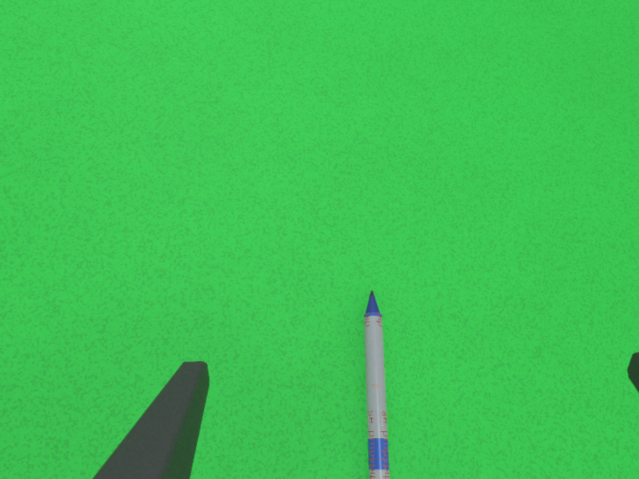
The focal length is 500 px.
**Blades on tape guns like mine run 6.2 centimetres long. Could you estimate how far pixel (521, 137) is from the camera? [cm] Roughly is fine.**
~28 centimetres

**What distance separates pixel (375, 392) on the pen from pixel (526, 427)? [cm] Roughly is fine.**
~7 centimetres

